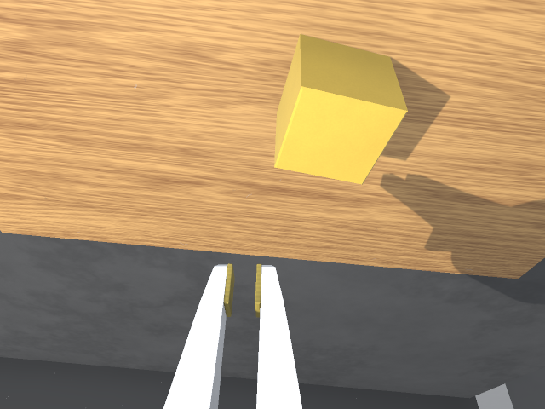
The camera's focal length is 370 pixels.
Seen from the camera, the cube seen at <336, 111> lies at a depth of 150 mm.
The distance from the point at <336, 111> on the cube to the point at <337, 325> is 331 mm.
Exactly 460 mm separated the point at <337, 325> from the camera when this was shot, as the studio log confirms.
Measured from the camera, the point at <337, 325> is 460 mm away.
